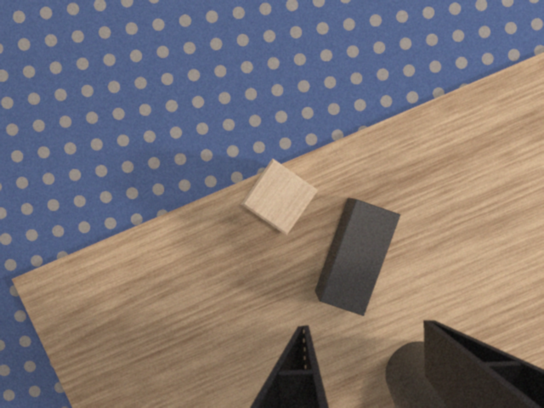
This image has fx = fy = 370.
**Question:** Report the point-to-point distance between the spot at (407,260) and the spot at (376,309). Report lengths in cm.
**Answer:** 3.9 cm.

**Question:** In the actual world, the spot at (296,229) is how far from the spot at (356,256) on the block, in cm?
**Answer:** 4.4 cm.

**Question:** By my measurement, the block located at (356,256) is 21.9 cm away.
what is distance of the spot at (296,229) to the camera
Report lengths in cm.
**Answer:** 24.2 cm.

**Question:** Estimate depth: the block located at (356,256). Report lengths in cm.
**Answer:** 21.9 cm.

